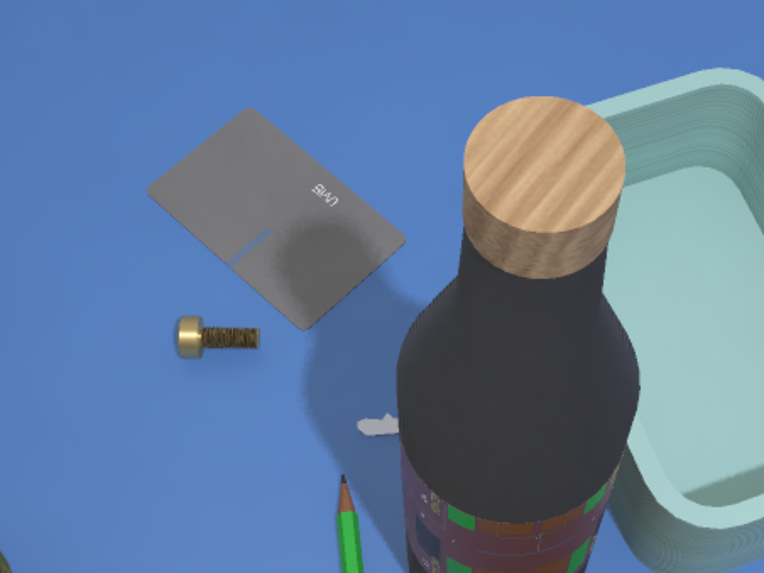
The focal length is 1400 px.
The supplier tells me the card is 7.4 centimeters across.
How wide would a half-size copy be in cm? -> 3.7 centimeters
